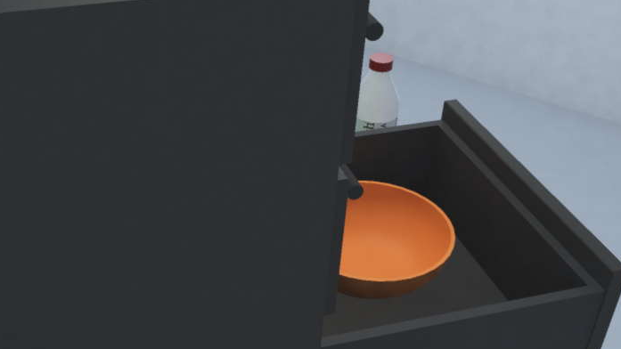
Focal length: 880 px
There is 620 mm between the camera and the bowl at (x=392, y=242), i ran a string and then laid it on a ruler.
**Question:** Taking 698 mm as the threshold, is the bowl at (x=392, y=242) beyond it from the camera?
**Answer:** No

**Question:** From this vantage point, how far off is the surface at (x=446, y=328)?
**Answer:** 472 mm

